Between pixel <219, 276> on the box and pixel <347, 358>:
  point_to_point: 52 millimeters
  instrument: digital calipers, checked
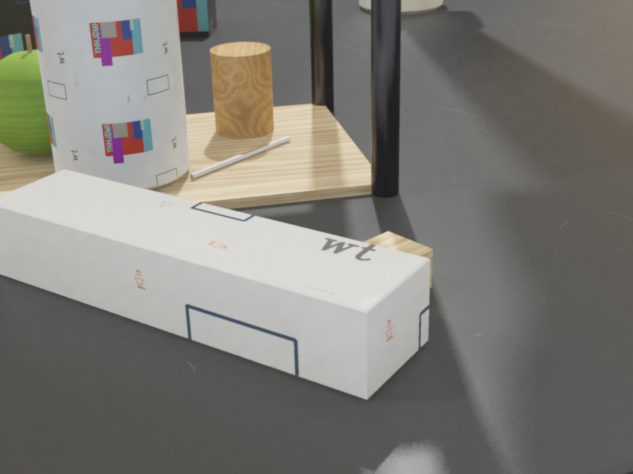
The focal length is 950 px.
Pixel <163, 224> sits 347 millimeters from the camera.
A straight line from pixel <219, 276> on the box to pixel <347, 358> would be 52 millimeters long.
